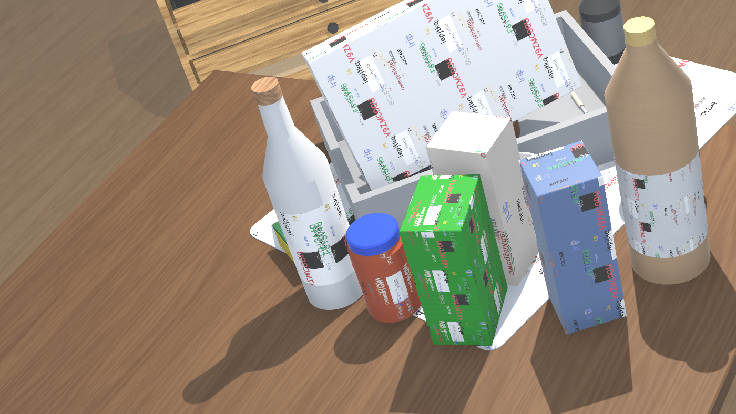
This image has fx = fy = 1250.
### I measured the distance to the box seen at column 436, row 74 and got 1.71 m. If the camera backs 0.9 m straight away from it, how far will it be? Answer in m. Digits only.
2.61

